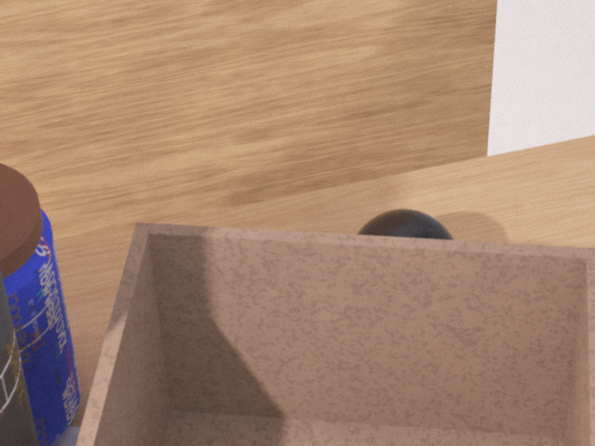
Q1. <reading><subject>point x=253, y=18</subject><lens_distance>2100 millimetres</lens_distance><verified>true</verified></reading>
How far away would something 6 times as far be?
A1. 12600 millimetres.

